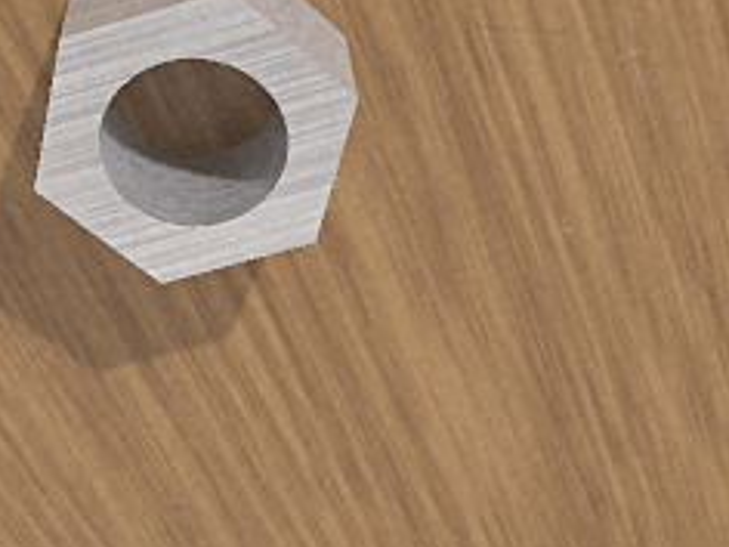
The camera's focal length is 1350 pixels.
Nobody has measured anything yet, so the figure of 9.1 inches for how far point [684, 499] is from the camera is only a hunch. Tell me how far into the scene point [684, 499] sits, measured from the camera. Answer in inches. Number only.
8.1

